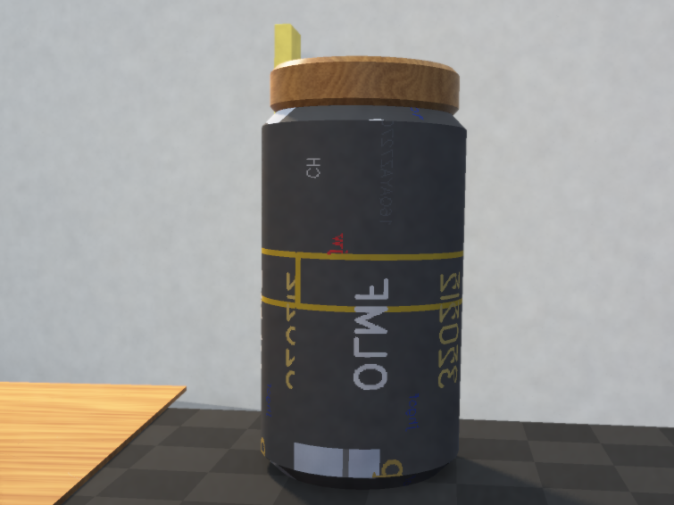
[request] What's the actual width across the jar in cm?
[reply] 6.7 cm
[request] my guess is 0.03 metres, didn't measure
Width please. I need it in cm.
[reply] 6.7 cm
